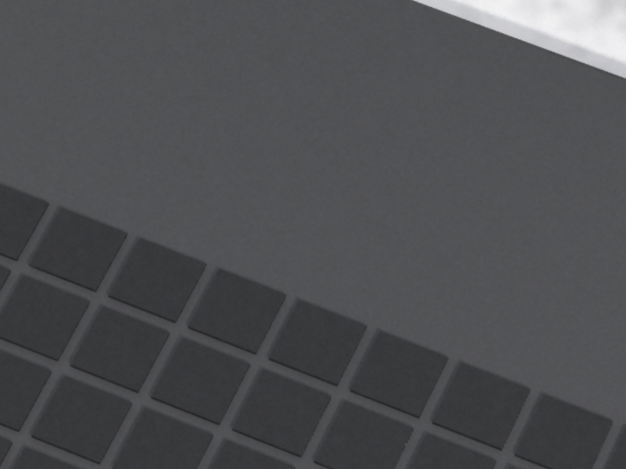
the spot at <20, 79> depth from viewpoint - 86.7 cm
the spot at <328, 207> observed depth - 85.1 cm
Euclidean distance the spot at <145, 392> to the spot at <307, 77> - 8.9 cm
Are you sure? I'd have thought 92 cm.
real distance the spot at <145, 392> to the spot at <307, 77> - 8.9 cm
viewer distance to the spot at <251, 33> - 87.5 cm
